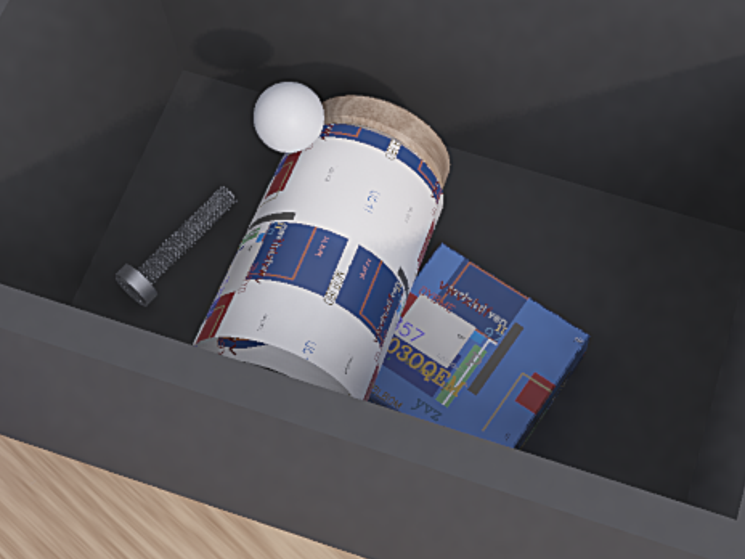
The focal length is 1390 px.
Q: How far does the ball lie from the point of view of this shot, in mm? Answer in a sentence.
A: The camera is separated from the ball by 534 mm.
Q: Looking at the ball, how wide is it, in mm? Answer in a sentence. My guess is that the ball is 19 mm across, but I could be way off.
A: The ball measures 27 mm across.
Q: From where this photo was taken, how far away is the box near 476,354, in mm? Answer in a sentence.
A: The box near 476,354 sits 564 mm from the camera.
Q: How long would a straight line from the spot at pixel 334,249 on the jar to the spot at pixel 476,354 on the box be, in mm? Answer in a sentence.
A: Measured in 3D, the distance from the spot at pixel 334,249 on the jar to the spot at pixel 476,354 on the box is 83 mm.
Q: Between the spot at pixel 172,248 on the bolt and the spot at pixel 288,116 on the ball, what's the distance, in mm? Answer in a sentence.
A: Taking depth into account, the spot at pixel 172,248 on the bolt and the spot at pixel 288,116 on the ball are 102 mm apart.
